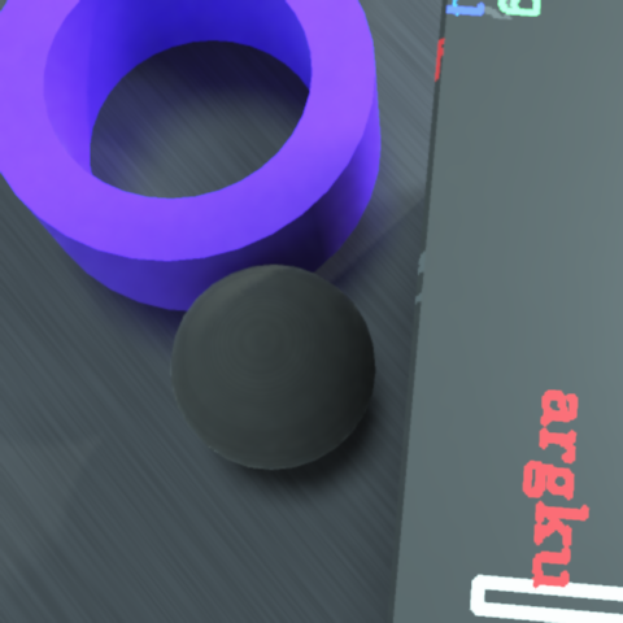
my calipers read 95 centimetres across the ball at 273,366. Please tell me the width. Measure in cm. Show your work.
95 centimetres can't be right, so I'll go by the picture.
Depth ≈ 31.7 cm
Edges: (201, 438), (344, 295)
Apparent span = √((344 - 201)² + (438 - 295)²) = 202 px
Focal length ≈ 1180 px
Physical span = depth × apparent span / focal length = 31.7 × 202 / 1180 = 5.4 cm
